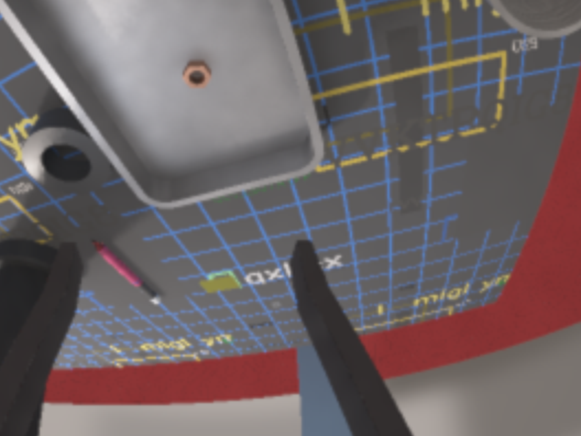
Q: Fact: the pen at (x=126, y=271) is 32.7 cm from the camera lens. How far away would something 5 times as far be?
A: That comes to 163.5 cm.
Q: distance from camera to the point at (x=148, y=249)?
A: 31.6 cm from the camera.
